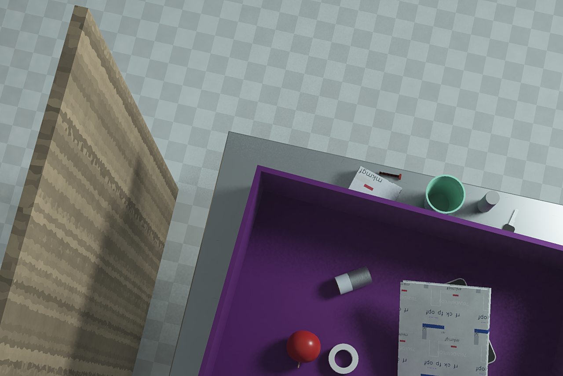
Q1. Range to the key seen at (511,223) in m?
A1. About 1.94 m.

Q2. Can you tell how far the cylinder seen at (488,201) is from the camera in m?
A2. I'd estimate 1.87 m.

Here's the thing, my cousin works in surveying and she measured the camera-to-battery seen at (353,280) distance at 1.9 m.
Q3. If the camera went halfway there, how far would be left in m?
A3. It works out to 0.95 m.

